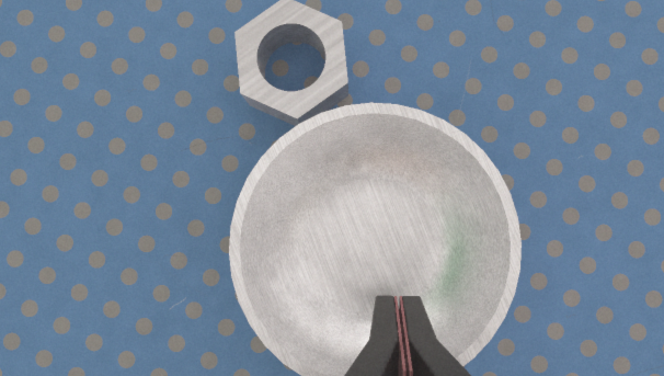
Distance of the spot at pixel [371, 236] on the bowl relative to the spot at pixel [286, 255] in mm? 27 mm.
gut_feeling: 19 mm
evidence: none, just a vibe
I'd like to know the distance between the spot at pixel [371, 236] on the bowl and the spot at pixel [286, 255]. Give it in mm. 27 mm.
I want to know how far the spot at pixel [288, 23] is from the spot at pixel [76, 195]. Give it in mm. 88 mm.
